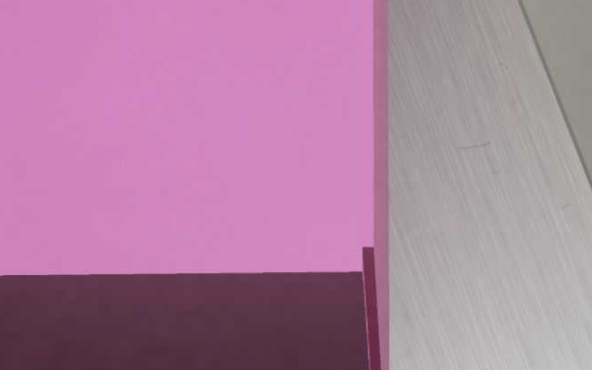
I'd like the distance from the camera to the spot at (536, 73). about 148.9 centimeters
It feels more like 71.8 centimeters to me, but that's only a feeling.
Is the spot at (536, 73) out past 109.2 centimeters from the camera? yes
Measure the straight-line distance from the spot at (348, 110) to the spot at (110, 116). about 7.5 centimeters
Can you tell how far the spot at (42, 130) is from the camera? about 117.9 centimeters
